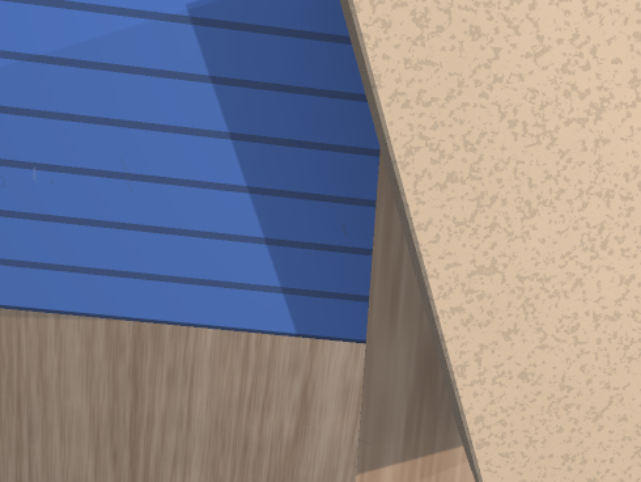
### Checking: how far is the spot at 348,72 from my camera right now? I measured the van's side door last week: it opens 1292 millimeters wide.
177 millimeters.

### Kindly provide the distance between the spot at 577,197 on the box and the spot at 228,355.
835 millimeters.

